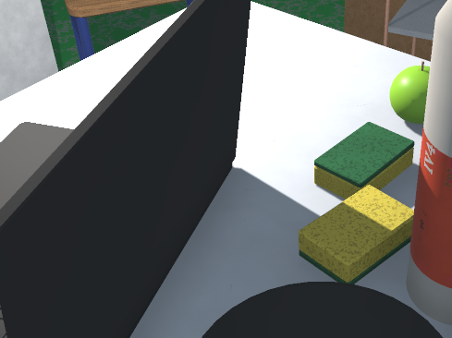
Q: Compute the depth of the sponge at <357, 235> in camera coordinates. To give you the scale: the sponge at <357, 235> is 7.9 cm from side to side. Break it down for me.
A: True size ≈ 7.9 cm (your figure)
Edges: (336, 206), (379, 263)
Size in the image = √((379 − 336)² + (263 − 206)²) = 71 px
Focal length ≈ 750 px
Distance = focal length × true size ÷ size in the image = 750 × 7.9 ÷ 71 = 83.5 cm
